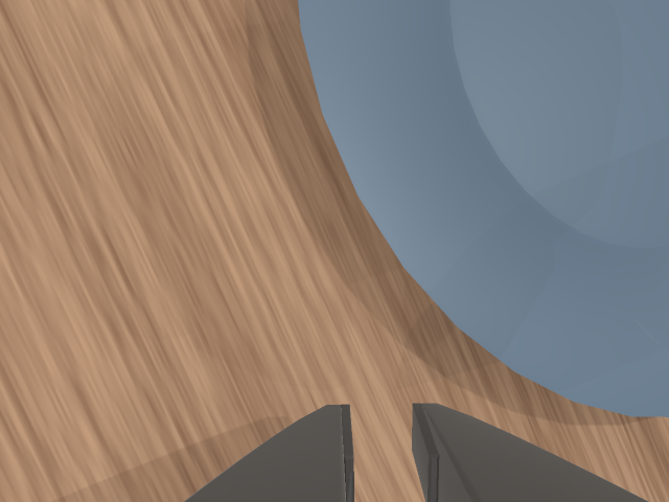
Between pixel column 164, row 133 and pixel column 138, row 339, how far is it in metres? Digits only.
0.046
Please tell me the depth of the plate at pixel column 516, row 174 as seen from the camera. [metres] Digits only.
0.154
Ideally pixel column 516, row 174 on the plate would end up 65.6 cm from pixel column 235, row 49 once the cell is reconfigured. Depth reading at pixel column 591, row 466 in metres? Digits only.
0.159
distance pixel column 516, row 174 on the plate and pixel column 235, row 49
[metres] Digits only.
0.081
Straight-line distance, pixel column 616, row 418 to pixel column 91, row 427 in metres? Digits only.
0.142
